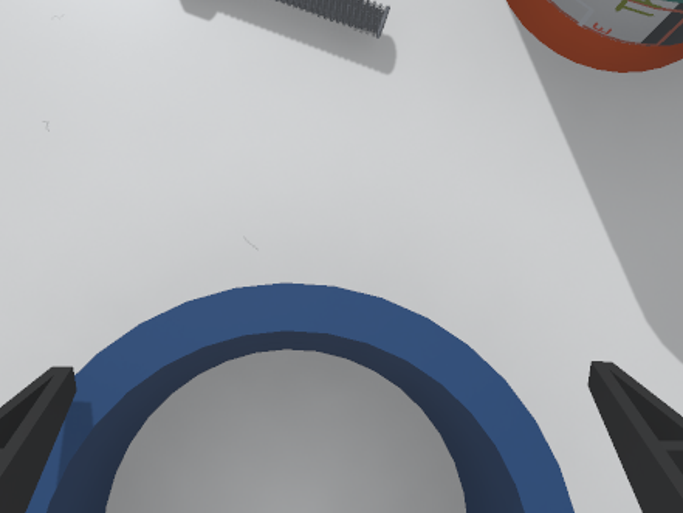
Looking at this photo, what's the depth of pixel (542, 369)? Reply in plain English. Close to 18 centimetres.
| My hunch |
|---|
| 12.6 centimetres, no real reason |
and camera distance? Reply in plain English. Estimated at 18 centimetres.
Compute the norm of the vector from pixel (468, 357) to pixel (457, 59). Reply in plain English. Straight line: 8.7 centimetres.
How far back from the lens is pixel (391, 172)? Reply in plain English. It's roughly 18.5 centimetres from the lens.
